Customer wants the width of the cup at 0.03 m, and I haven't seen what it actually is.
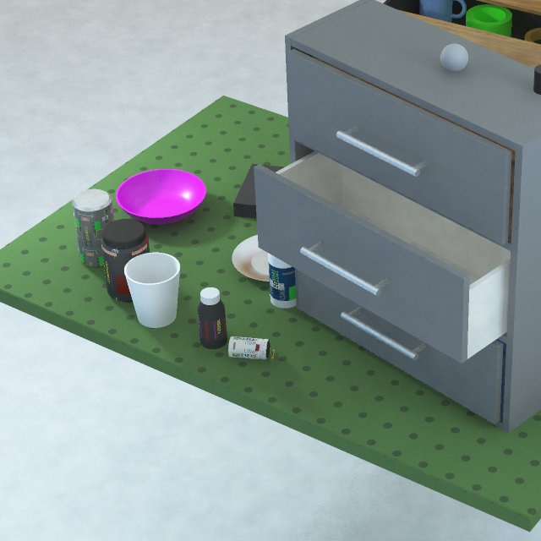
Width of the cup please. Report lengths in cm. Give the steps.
Distance ≈ 274.9 cm
Edge pixels: (129, 290), (177, 290)
Size in the image = 177 − 129 = 48 px
Focal length ≈ 1710 px
Physical size = distance × size in the image / focal length = 274.9 × 48 / 1710 = 7.7 cm
